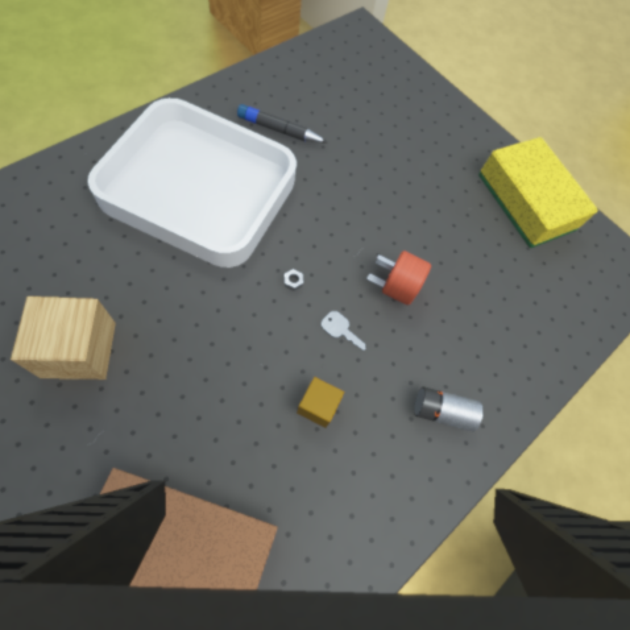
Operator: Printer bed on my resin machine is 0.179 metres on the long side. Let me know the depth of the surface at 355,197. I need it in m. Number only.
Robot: 0.473
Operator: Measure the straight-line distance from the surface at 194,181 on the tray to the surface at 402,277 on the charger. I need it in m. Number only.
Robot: 0.229
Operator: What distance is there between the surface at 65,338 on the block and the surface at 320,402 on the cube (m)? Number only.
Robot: 0.193
